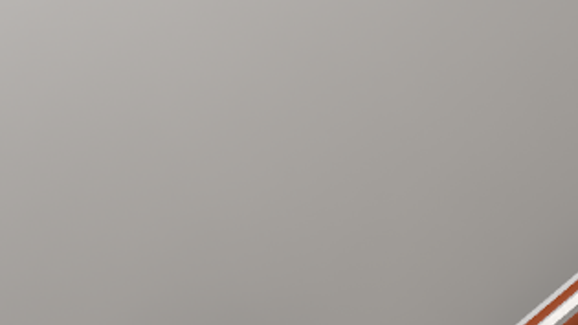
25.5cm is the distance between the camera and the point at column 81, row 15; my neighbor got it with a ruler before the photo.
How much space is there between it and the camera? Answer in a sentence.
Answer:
The camera is 25.5cm from the point at column 81, row 15.
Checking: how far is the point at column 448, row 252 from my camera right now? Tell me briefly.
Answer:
23.1cm.
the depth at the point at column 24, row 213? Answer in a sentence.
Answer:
The camera is 25.5cm from the point at column 24, row 213.
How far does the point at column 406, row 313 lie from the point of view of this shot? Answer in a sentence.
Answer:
It's 23.2cm away.
